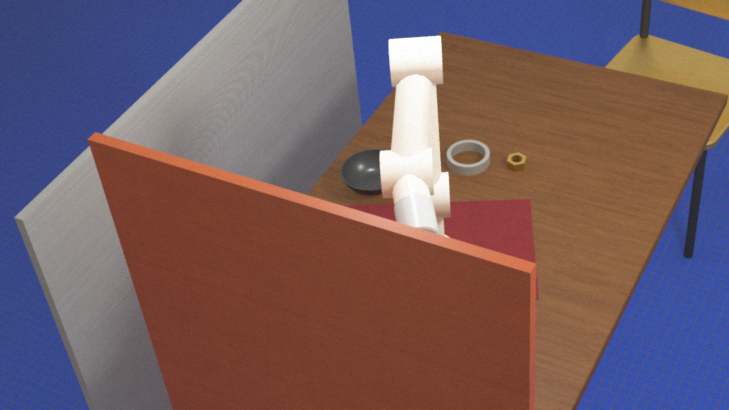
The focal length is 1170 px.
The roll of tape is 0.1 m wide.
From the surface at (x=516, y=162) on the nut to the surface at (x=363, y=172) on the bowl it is 0.3 m.
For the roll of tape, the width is 0.1 m.
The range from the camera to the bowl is 2.7 m.
